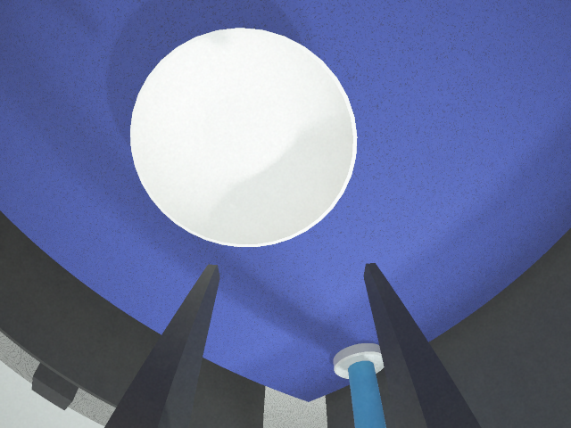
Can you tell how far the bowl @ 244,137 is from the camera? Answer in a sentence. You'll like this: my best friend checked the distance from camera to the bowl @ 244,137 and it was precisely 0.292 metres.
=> The range from the camera to the bowl @ 244,137 is 0.292 metres.
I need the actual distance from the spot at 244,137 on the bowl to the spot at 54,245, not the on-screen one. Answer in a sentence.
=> From the spot at 244,137 on the bowl to the spot at 54,245 it is 0.372 metres.
